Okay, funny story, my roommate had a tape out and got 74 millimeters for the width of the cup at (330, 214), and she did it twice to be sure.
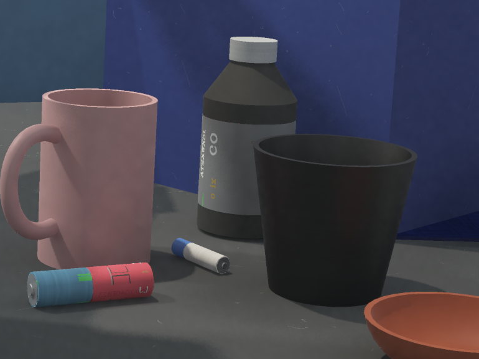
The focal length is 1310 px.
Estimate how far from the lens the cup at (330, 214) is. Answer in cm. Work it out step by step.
Real span = 7.4 cm (given)
Edges: (260, 215), (399, 225)
Apparent span = √((399 − 260)² + (225 − 215)²) = 139 px
Distance = focal length × real span / apparent span = 1310 × 7.4 / 139 = 69.7 cm
